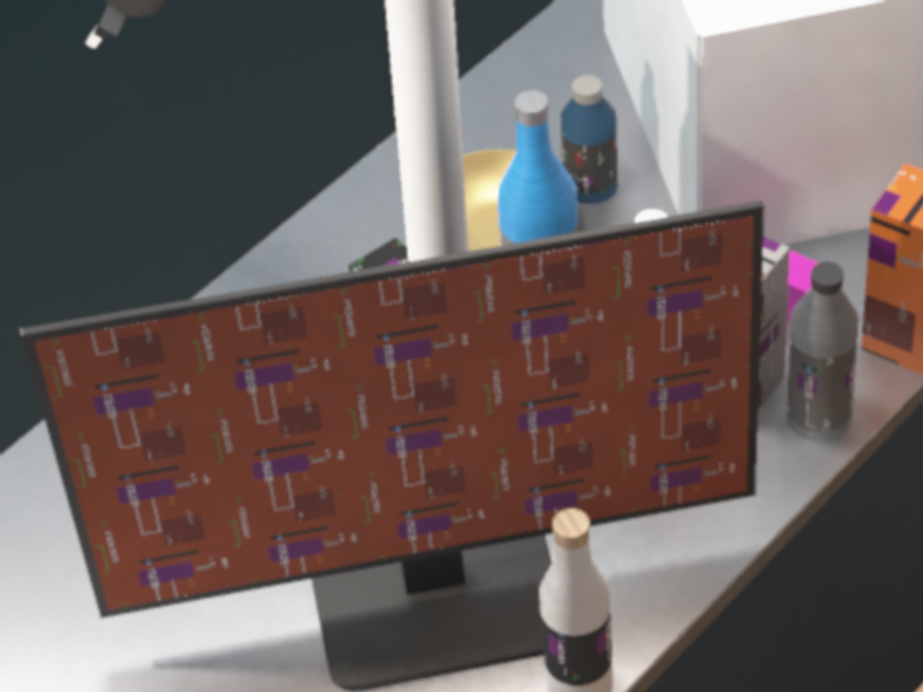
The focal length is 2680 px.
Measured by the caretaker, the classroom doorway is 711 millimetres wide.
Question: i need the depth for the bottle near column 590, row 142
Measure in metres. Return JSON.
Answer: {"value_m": 2.72}

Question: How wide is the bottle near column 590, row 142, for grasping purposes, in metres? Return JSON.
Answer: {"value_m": 0.06}

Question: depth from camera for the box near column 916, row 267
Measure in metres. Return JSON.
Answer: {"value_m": 2.52}

